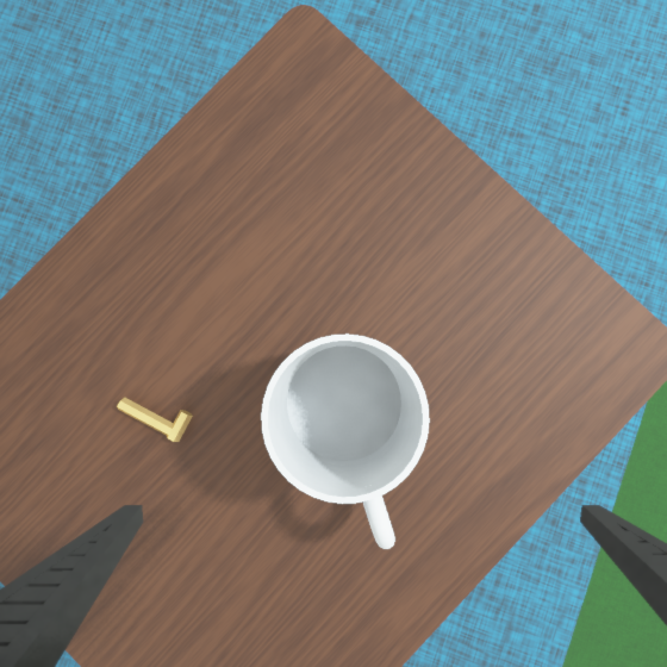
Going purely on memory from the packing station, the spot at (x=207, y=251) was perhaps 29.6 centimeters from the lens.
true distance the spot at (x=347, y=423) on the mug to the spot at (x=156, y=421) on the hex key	12.3 centimeters
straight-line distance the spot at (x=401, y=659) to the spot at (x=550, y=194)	32 centimeters
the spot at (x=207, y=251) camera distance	30.5 centimeters
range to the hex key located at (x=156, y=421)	29.1 centimeters
